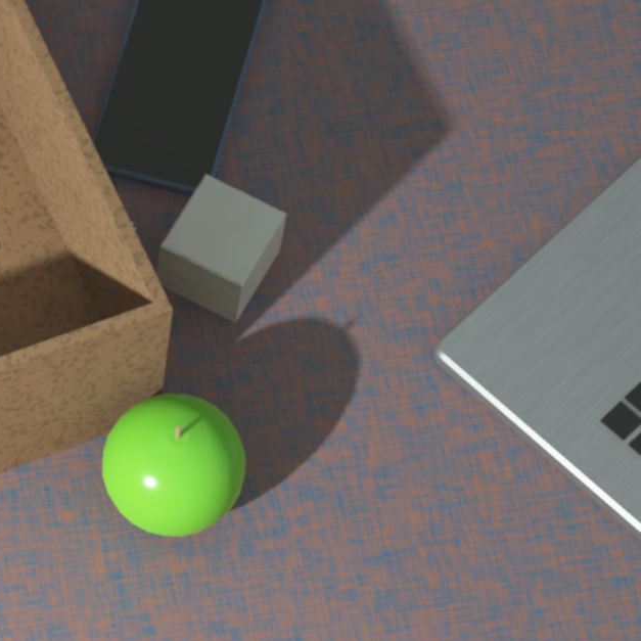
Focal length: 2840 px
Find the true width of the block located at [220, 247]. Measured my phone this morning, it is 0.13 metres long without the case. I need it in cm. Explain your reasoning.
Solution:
Depth ≈ 149.4 cm
Edge pixels: (174, 224), (266, 271)
Apparent size = √((266 - 174)² + (271 - 224)²) = 103 px
True size = depth · apparent size / focal length = 149.4 · 103 / 2840 = 5.4 cm
